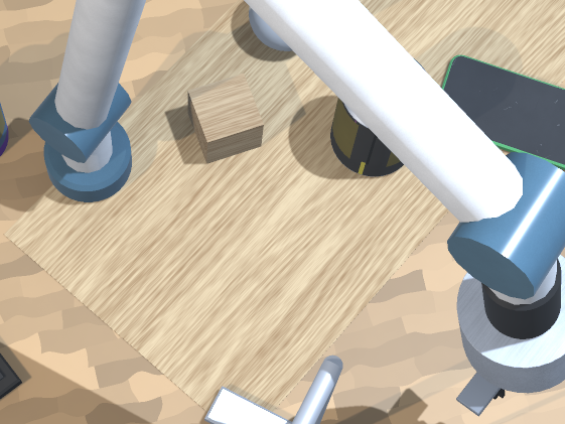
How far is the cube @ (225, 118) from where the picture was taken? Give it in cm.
125.8
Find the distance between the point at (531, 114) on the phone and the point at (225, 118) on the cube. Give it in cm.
27.5
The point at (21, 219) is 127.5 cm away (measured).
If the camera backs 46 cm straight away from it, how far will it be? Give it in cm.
173.5
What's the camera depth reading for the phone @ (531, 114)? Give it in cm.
132.5
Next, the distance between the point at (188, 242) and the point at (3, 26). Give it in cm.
26
